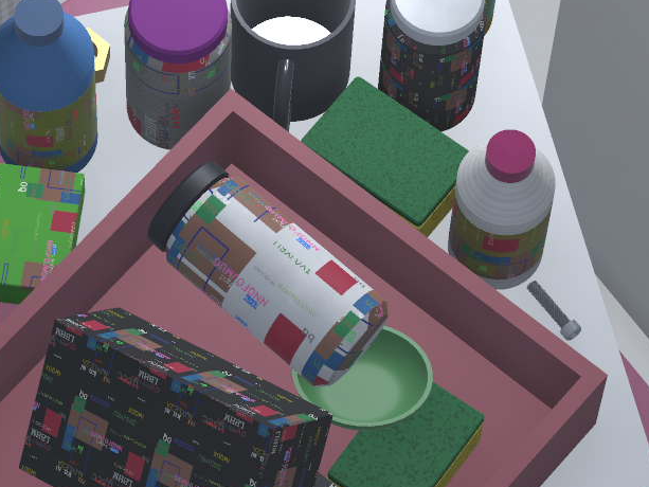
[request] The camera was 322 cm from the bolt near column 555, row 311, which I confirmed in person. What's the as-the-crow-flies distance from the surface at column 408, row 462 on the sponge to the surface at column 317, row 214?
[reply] 25 cm.
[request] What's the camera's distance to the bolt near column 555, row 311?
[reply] 322 cm.
